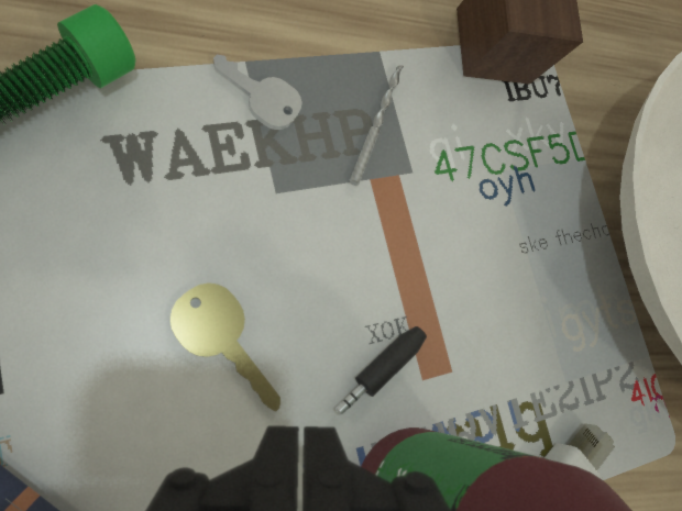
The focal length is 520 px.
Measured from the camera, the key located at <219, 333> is 18.6 cm away.
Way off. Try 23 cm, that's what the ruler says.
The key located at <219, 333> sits 23 cm from the camera.
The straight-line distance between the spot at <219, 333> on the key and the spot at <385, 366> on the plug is 7.8 cm.
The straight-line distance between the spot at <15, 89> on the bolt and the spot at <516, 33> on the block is 23.6 cm.
